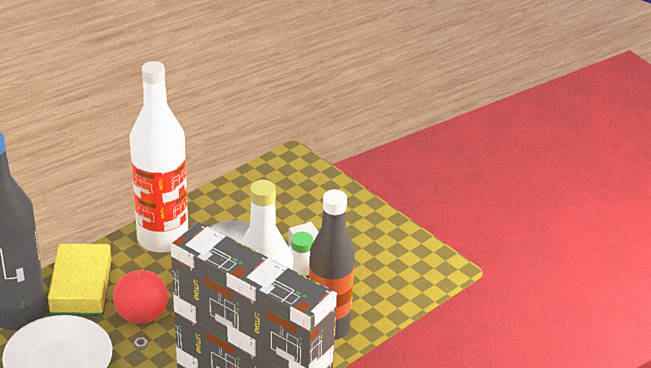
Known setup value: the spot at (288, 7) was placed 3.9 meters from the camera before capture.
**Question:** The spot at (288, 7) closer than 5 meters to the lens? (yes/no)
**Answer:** Yes

